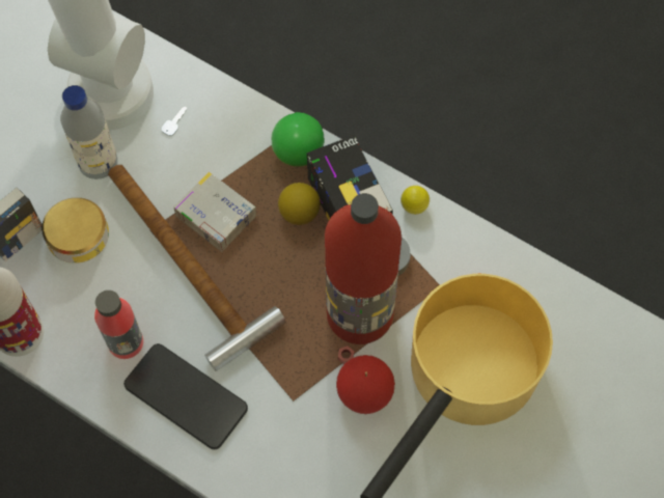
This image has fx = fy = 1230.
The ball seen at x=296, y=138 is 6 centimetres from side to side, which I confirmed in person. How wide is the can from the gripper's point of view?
7 centimetres
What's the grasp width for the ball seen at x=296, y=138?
6 centimetres
